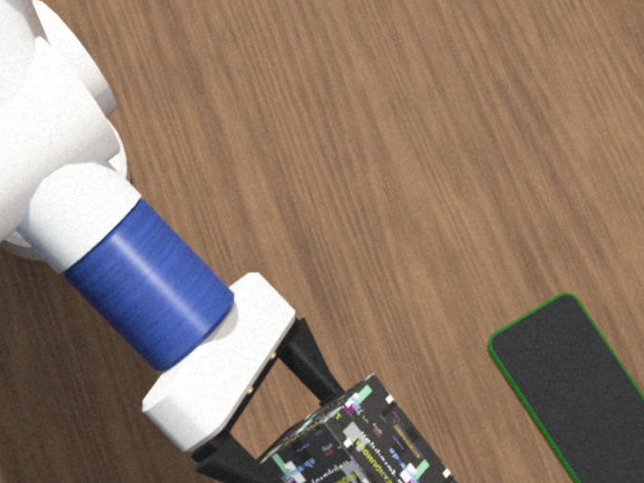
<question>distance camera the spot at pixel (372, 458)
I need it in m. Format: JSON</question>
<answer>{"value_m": 1.081}</answer>
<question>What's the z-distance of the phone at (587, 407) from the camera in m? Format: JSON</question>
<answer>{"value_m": 1.268}</answer>
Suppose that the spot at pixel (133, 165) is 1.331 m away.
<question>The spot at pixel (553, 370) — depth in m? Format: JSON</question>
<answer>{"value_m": 1.276}</answer>
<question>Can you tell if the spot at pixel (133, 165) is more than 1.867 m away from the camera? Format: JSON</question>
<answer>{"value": false}</answer>
